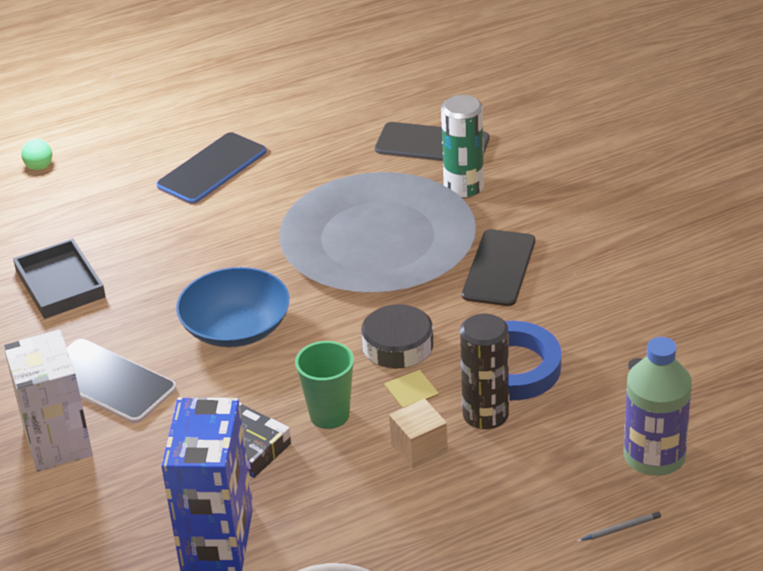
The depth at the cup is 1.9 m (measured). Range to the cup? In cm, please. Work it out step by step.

Depth = 190.0 cm (as stated)
Answer: 190.0 cm
